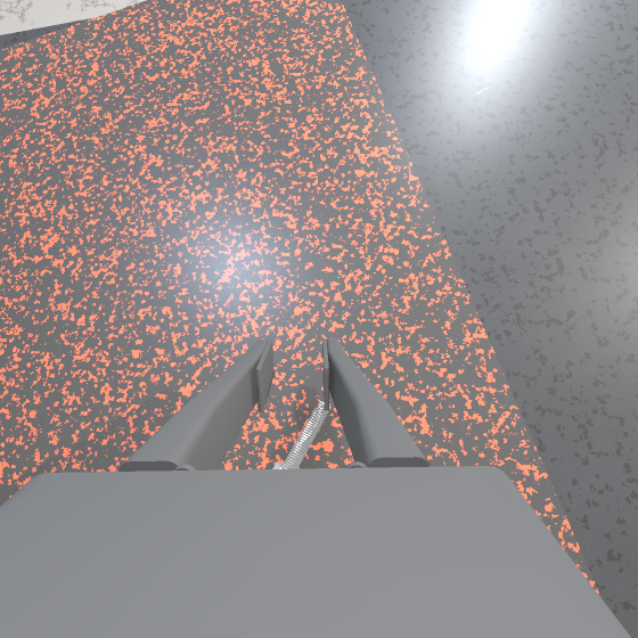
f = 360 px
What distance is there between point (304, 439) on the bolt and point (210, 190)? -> 6.5 inches.
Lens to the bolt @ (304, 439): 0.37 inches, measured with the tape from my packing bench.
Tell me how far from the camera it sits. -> It looks closer to 7.2 inches, so I'd double-check that 0.37 inches.
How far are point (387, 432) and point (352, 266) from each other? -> 5.5 inches.
